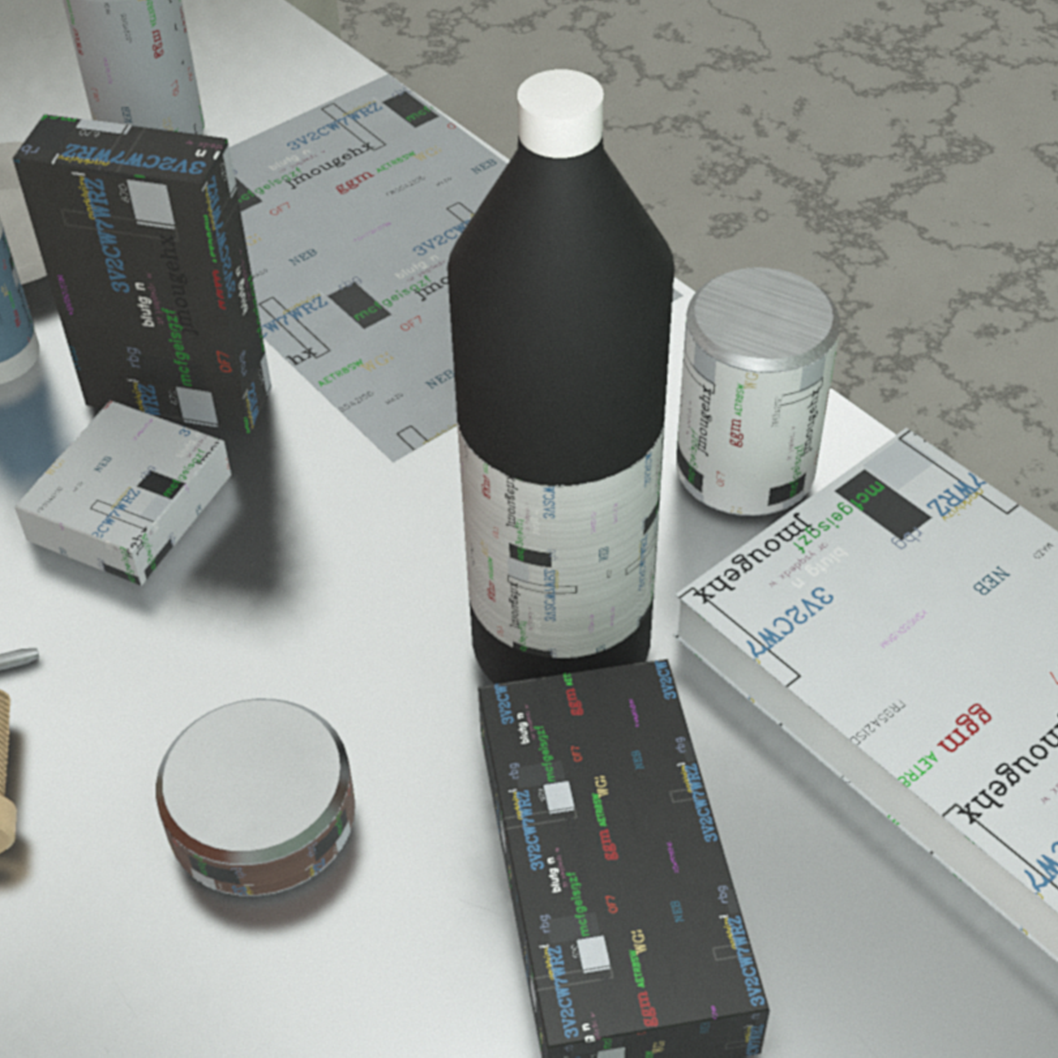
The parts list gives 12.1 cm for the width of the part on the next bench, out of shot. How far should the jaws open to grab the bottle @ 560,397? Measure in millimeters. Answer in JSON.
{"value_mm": 85}
